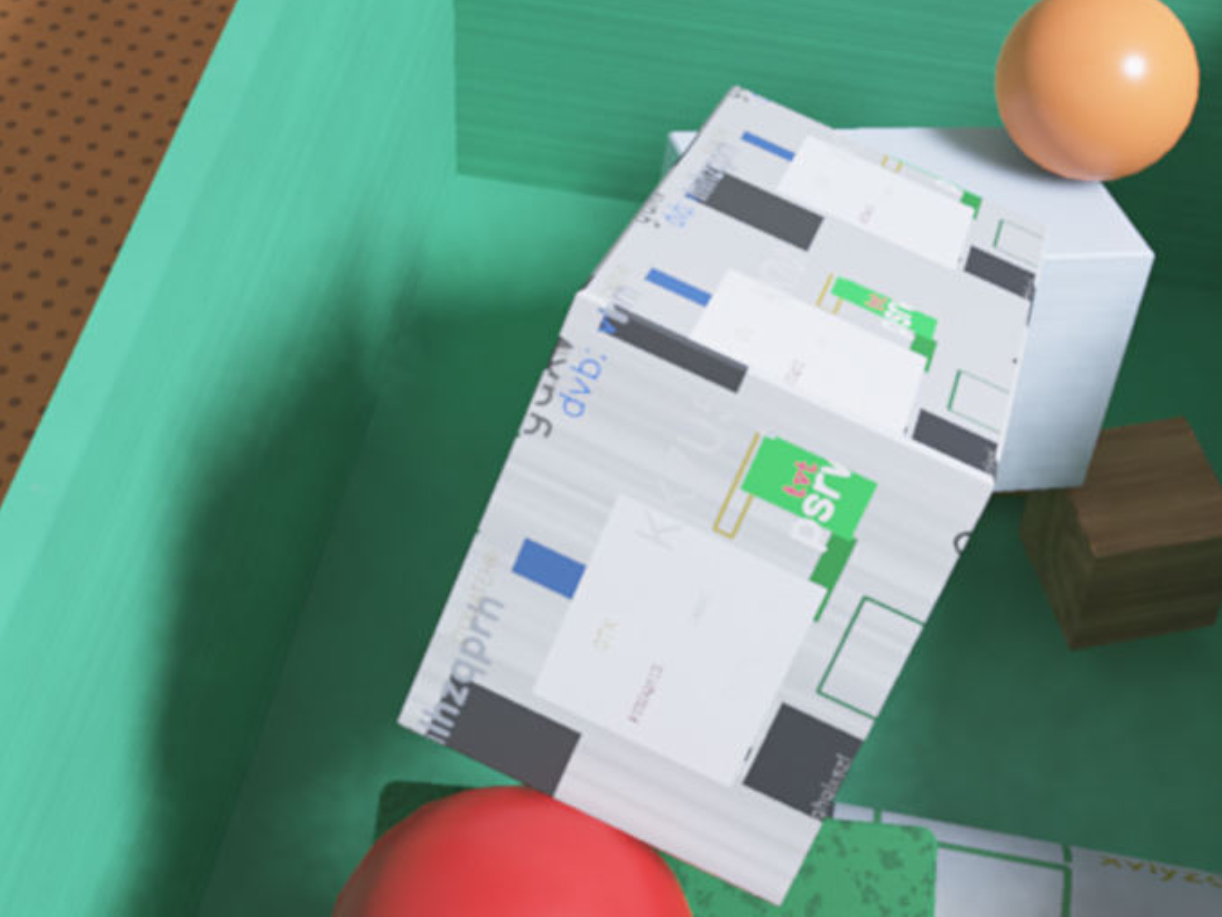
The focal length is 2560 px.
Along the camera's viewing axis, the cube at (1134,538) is 57cm out.
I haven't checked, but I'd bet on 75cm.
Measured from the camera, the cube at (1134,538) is 57cm away.
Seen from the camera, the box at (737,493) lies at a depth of 38cm.
